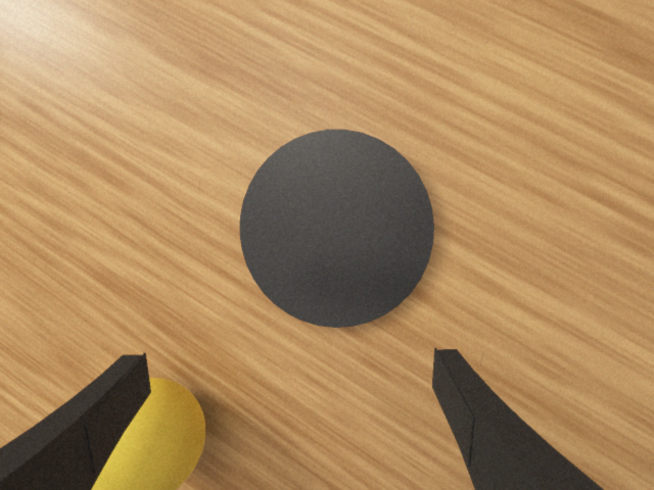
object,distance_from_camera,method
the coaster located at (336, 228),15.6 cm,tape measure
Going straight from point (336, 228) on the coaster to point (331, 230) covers 0.2 cm.
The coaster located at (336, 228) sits 15.6 cm from the camera.
